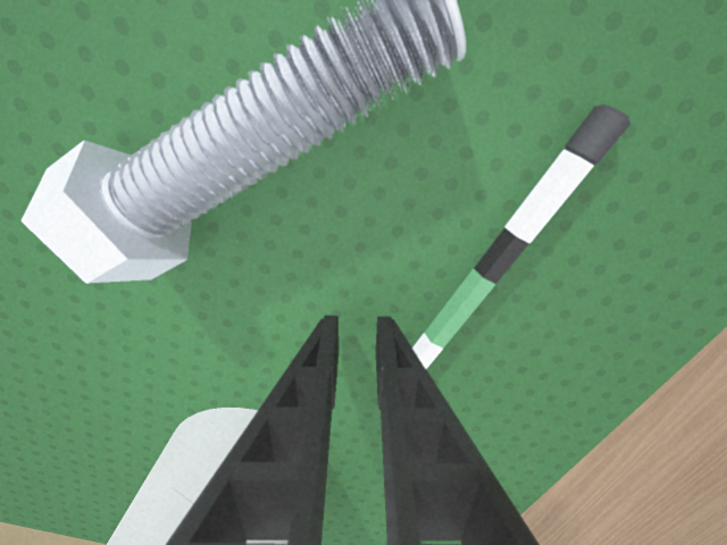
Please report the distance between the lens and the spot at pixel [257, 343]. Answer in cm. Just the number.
13
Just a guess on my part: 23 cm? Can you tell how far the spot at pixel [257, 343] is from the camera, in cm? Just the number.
13
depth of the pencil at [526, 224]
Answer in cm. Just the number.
9
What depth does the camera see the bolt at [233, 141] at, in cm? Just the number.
7
